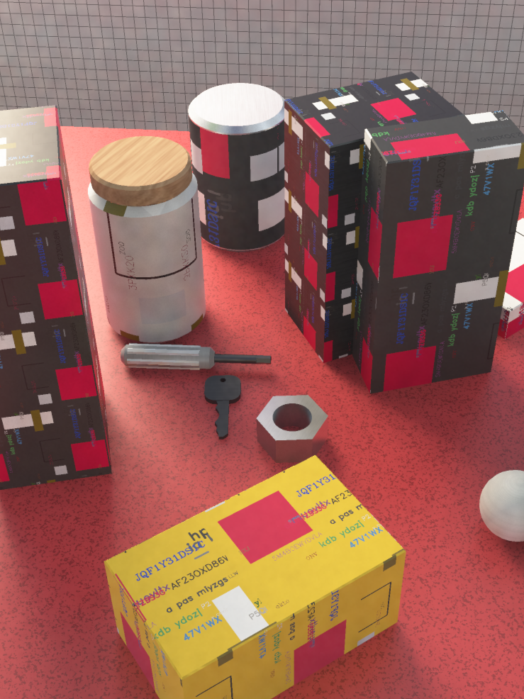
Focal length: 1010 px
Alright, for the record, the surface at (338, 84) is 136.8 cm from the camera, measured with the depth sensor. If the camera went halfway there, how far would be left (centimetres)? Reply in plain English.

Going by the figure you gave, it's 68.4 cm.

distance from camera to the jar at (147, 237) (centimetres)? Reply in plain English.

Along the camera's viewing axis, the jar at (147, 237) is 79.7 cm out.

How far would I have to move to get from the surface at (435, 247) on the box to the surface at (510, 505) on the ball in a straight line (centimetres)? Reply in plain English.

Going straight from the surface at (435, 247) on the box to the surface at (510, 505) on the ball covers 19.4 cm.

